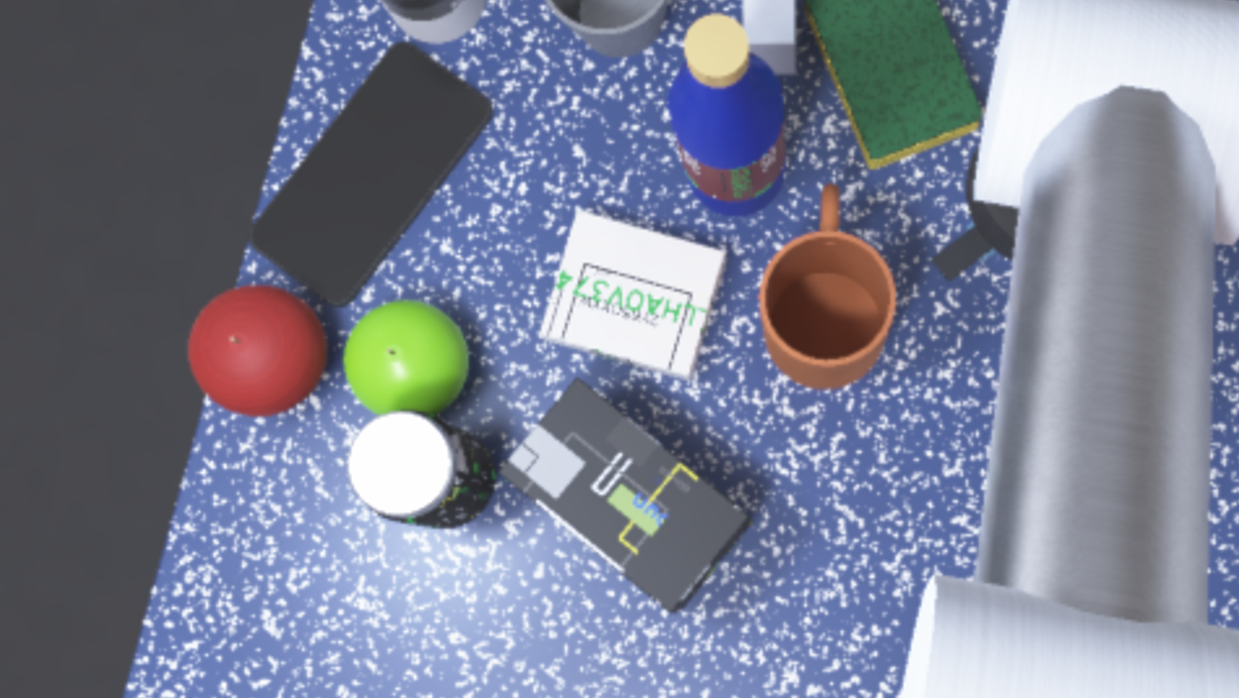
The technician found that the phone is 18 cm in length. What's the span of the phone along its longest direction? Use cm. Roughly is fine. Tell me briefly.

18 cm.

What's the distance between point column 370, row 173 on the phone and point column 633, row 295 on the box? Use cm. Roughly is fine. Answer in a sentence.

I get 21 cm.

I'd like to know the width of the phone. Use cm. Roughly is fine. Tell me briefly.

9 cm wide.

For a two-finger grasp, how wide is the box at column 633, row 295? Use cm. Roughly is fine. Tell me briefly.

11 cm wide.

